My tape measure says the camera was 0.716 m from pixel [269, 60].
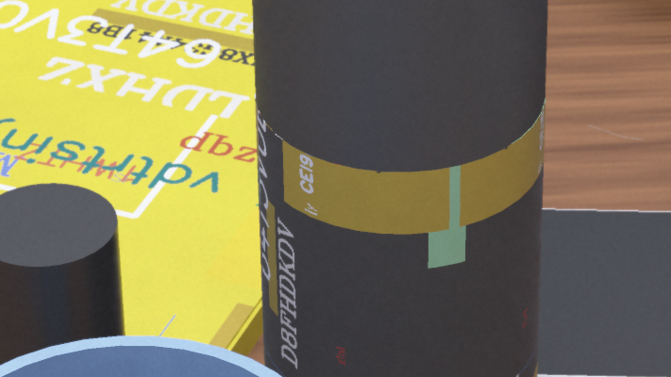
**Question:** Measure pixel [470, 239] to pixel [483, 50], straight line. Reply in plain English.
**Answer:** Taking depth into account, pixel [470, 239] and pixel [483, 50] are 0.054 m apart.

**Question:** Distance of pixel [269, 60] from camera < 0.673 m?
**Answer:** Nope.

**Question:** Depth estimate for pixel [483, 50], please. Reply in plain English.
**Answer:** The distance from the camera to pixel [483, 50] is 0.699 m.

